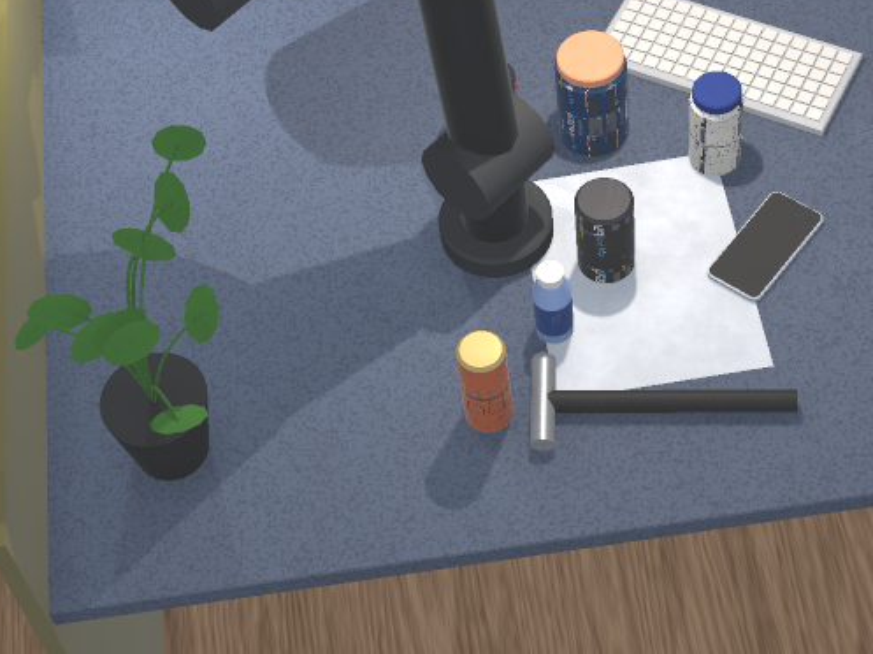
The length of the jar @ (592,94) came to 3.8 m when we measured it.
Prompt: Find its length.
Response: About 0.15 m, going by the photo. Is 3.8 m a typo?

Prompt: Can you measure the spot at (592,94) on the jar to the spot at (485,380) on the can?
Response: Roughly 0.4 m

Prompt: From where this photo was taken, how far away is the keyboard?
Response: Roughly 2.48 m

